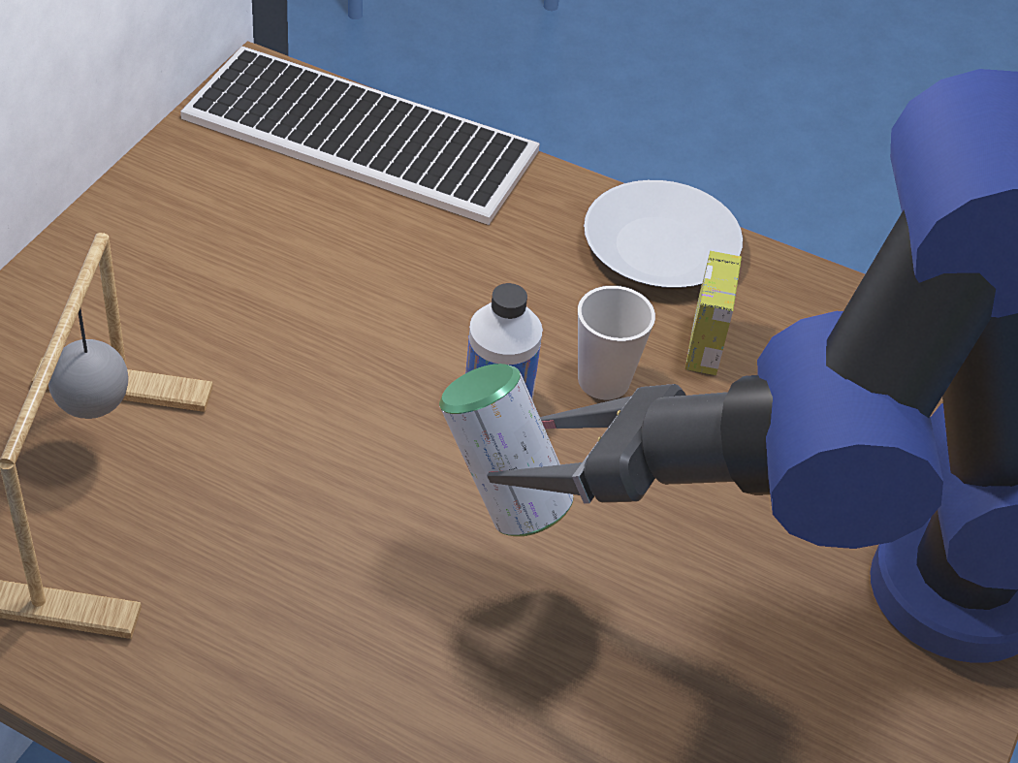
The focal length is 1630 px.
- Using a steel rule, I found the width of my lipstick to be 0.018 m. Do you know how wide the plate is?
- 0.15 m
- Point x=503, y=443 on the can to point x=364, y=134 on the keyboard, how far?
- 0.58 m
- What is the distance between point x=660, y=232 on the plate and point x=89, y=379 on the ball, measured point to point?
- 0.61 m
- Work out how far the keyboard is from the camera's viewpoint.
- 1.7 m
